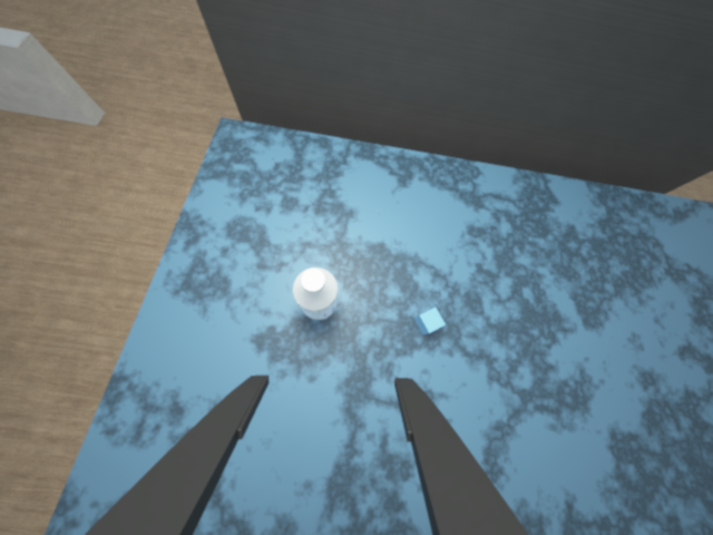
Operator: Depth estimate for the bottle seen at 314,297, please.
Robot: 35.2 centimetres
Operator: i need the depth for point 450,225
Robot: 56.2 centimetres
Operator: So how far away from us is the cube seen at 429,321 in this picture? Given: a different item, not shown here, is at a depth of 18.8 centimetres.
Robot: 45.1 centimetres
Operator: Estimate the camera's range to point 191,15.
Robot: 161.9 centimetres
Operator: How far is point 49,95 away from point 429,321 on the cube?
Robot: 187.7 centimetres
